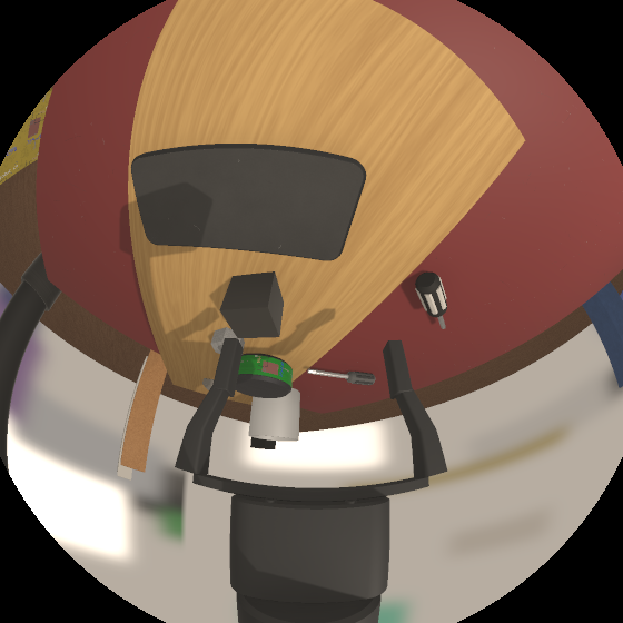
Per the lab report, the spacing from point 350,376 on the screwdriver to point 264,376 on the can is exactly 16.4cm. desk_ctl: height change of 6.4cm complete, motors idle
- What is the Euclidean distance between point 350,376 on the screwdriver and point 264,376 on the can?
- 16.4cm
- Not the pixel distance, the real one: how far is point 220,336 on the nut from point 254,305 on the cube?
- 13.2cm
